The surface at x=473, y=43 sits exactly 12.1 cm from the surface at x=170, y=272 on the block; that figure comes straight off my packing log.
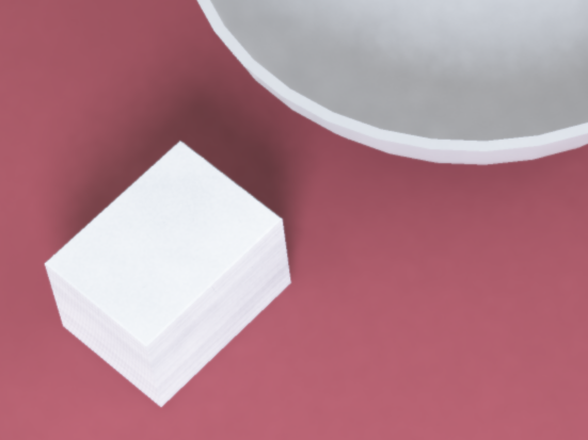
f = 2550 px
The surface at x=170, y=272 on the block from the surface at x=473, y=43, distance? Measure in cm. 12.1
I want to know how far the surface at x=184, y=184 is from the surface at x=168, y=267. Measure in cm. 2.5
